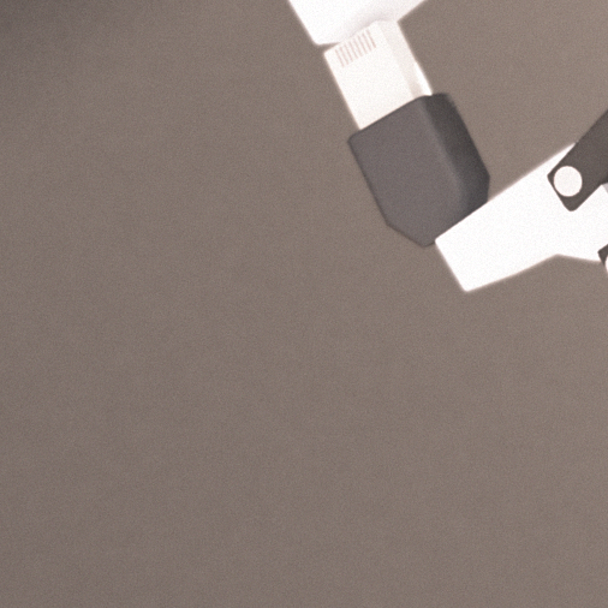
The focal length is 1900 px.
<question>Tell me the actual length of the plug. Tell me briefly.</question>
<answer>The true length of the plug, not its pixel size, is 1.4 inches.</answer>
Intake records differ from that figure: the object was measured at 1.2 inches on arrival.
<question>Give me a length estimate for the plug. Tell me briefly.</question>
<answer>The true length of the plug, not its pixel size, is 1.2 inches.</answer>
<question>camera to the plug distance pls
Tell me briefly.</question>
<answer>The plug sits 10.3 inches from the camera.</answer>
